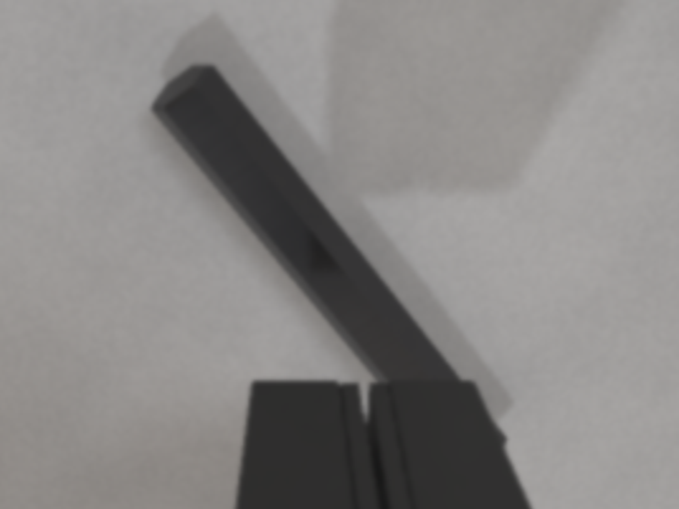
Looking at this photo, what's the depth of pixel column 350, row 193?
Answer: Somewhere near 4.9 inches.
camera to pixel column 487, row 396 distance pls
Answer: Roughly 5.5 inches from the viewpoint.
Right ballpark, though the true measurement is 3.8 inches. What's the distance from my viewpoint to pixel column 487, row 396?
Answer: That's 3.8 inches.
